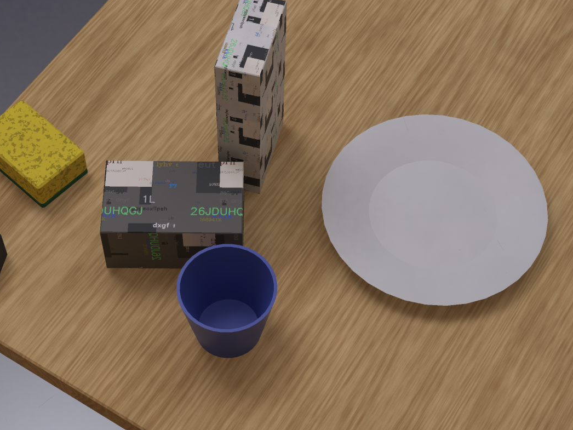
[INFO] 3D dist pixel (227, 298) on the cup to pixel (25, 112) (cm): 28.2
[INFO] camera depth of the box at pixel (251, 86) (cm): 113.8
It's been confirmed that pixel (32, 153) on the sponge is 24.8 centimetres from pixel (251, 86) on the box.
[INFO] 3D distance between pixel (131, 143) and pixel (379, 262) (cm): 27.9
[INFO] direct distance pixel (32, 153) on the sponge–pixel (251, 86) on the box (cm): 24.8
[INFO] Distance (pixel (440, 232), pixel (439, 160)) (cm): 8.3
